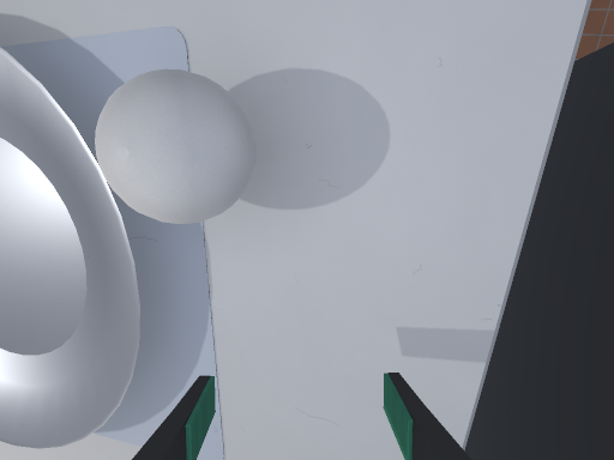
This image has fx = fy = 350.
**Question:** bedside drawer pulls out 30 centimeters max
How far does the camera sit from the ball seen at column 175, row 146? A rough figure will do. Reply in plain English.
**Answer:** 12 centimeters.

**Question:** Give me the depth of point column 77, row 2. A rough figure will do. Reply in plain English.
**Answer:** Depth: 18 centimeters.

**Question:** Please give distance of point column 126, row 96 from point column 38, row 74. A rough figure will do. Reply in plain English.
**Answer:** The distance is about 12 centimeters.

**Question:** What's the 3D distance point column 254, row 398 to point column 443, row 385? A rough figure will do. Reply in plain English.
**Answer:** Roughly 10 centimeters.

